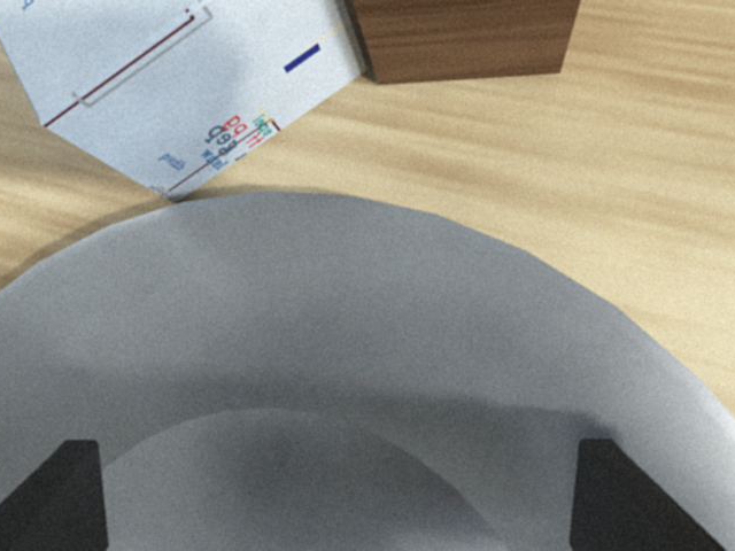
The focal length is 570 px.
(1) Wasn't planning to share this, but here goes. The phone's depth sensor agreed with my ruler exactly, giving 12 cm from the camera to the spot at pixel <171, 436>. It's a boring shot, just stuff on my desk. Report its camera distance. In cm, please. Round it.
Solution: 12 cm
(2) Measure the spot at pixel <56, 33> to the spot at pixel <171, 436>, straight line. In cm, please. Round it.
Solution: around 8 cm
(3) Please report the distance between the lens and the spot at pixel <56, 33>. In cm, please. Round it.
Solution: around 9 cm
